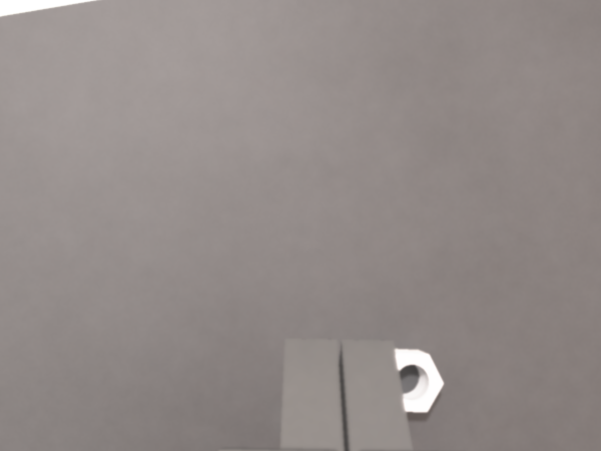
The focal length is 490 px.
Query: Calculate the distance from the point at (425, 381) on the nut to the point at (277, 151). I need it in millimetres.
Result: 83 millimeters.
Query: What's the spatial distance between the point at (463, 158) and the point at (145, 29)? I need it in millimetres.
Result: 109 millimeters.
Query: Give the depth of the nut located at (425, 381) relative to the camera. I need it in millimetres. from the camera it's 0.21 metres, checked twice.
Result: 210 millimeters.
